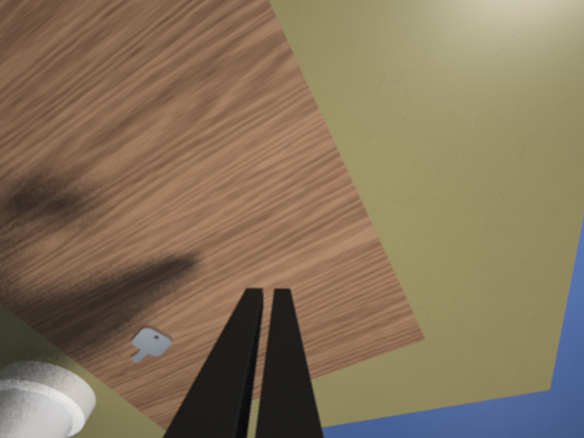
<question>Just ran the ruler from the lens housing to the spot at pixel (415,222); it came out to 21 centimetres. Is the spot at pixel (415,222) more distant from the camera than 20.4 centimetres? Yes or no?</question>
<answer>yes</answer>
